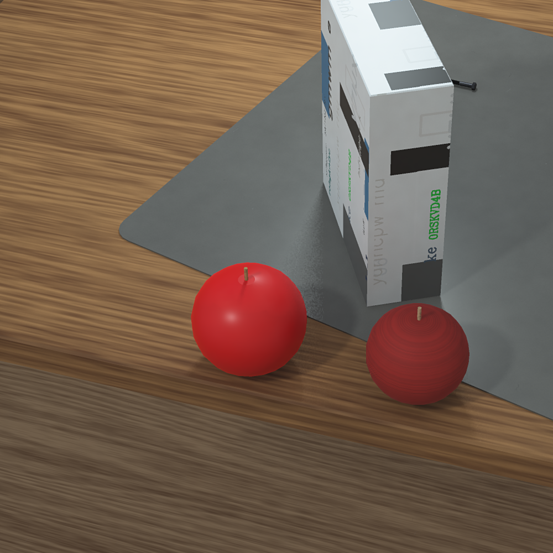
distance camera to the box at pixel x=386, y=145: 878 millimetres.
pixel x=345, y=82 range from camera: 926 millimetres.
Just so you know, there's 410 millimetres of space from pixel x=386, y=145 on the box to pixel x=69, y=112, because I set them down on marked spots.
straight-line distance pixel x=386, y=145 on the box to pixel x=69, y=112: 410 millimetres.
